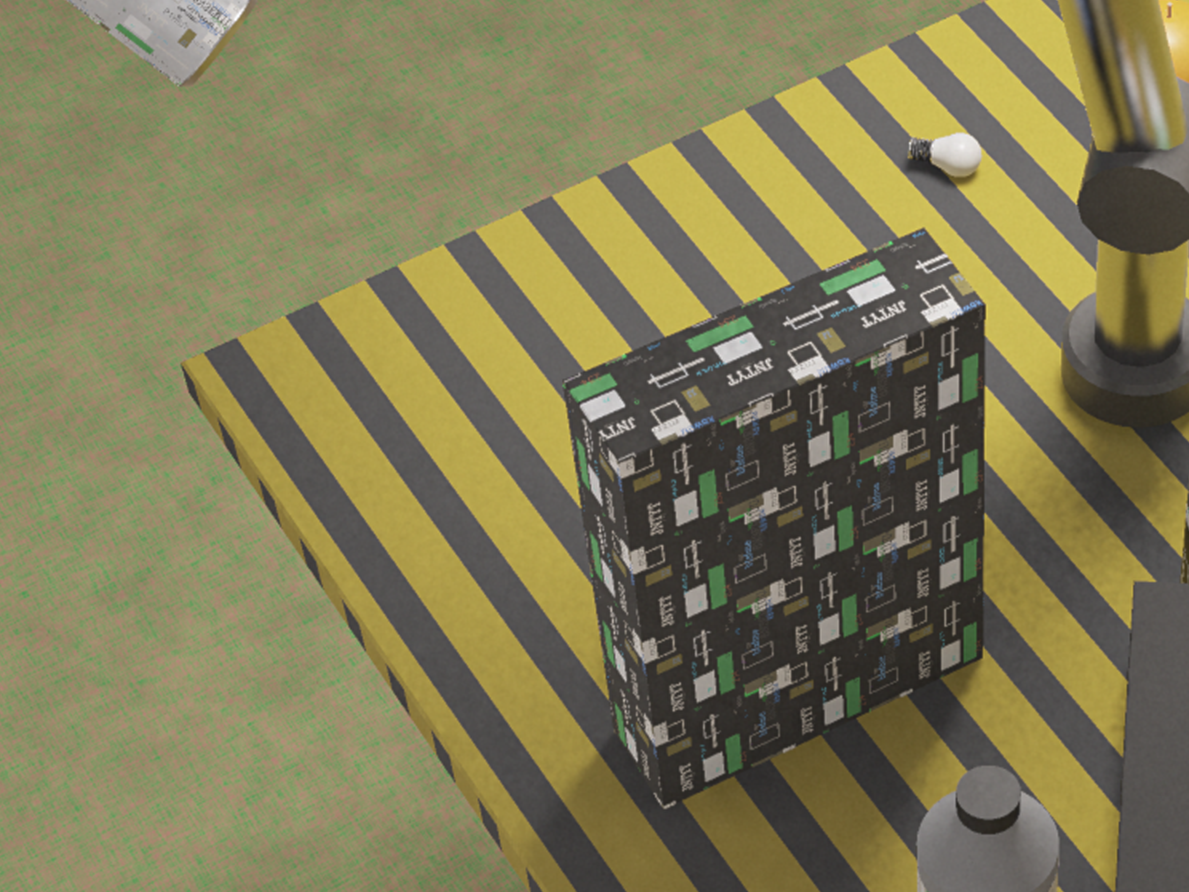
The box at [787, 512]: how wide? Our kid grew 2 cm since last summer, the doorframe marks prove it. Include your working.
Depth ≈ 160.4 cm
Edge pixels: (594, 602), (983, 437)
Span in pixels = √((983 − 594)² + (602 − 437)²) = 423 px
Focal length ≈ 3310 px
Physical span = depth × span in pixels / focal length = 160.4 × 423 / 3310 = 20.5 cm
